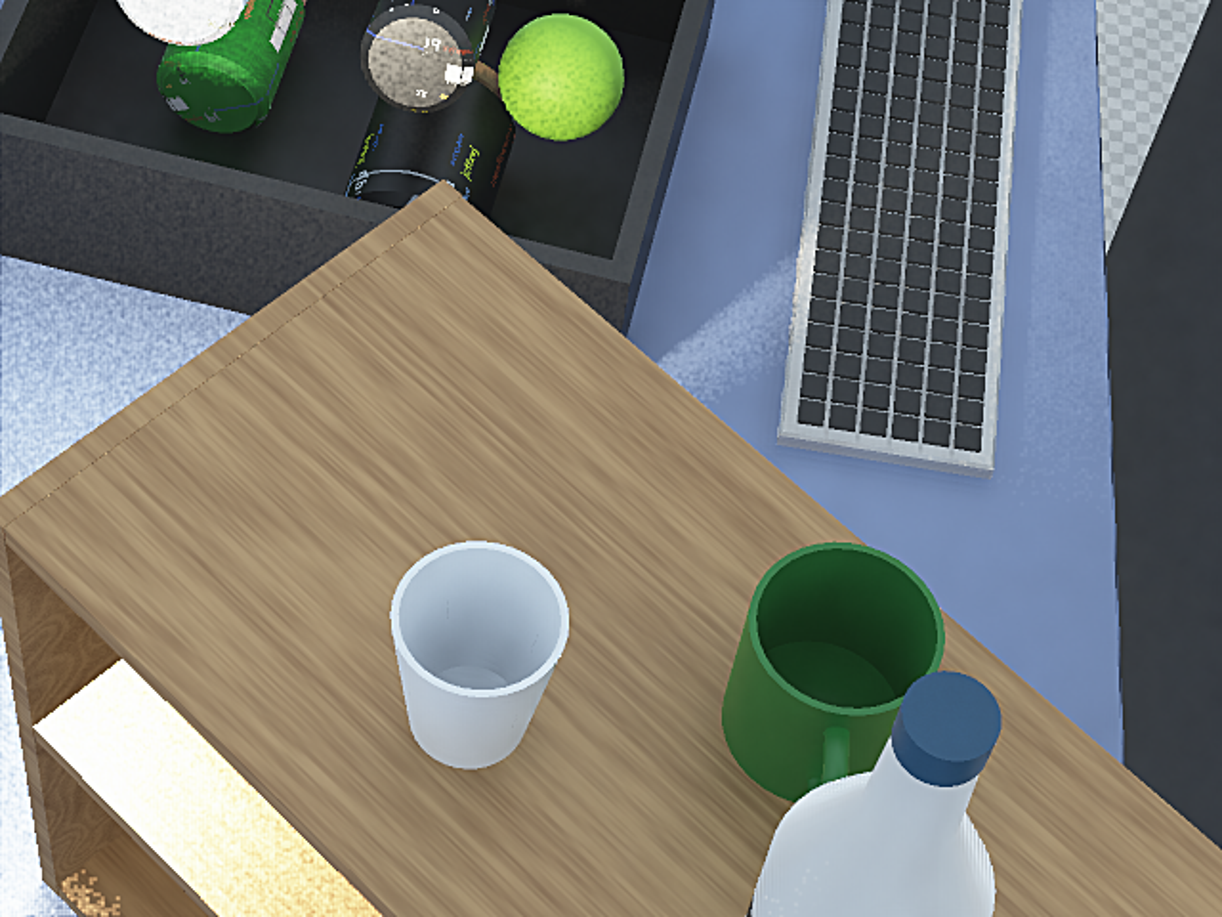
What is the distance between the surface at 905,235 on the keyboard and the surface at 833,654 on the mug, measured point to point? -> ~63.6cm
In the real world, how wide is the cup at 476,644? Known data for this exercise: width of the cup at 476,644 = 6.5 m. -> I think there's been a mix-up: it looks like 6.5cm, not 6.5 m.
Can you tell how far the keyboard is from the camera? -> ~177.7cm
